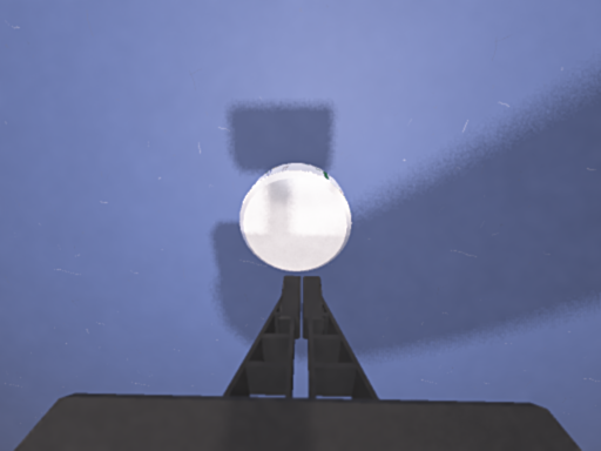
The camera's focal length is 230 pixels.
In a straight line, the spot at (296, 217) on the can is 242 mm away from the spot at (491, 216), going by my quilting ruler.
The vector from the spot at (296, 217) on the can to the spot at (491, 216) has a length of 242 mm.
